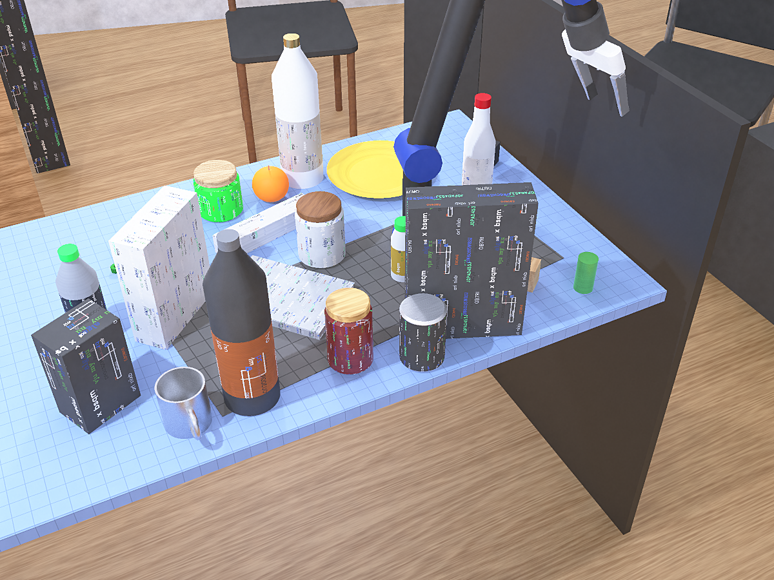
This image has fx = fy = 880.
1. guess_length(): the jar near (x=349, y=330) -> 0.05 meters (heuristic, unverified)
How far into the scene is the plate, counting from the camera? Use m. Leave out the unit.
1.86
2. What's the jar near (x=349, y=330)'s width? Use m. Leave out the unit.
0.07
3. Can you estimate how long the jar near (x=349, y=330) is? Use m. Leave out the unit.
0.14
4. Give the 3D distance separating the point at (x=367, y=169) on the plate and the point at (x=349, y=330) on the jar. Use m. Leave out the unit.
0.61
